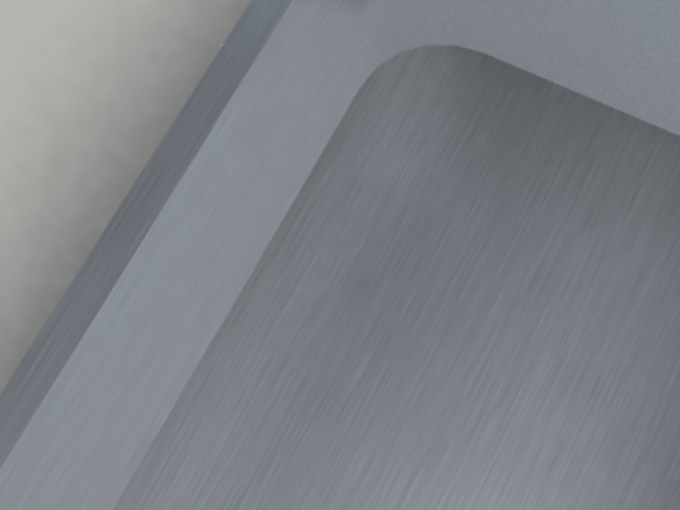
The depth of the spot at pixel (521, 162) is 15in.
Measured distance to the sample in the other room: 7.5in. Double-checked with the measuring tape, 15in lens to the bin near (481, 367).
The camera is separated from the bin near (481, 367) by 15in.
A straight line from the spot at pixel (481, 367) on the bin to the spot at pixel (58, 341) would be 5in long.
